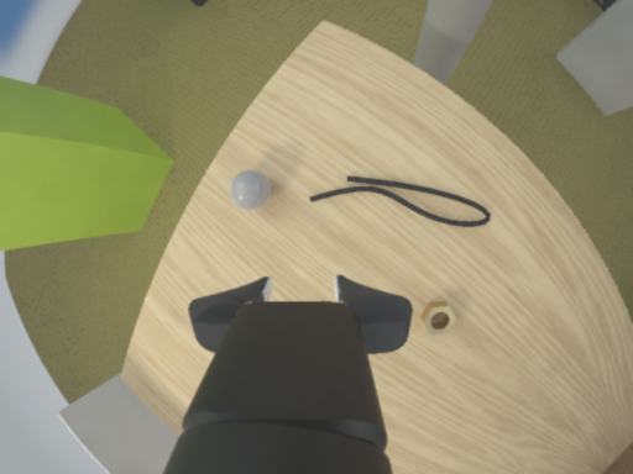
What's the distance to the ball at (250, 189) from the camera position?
23.9 cm.
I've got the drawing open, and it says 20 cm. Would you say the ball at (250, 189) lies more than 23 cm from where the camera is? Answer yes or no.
No.
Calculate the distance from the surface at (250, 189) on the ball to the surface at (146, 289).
110.1 cm.
